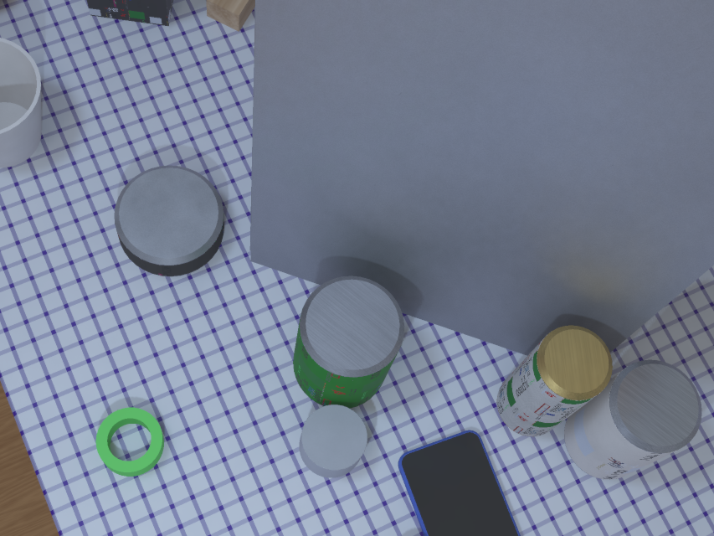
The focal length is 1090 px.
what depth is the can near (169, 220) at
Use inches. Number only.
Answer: 33.6
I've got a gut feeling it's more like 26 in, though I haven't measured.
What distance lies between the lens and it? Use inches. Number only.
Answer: 33.6
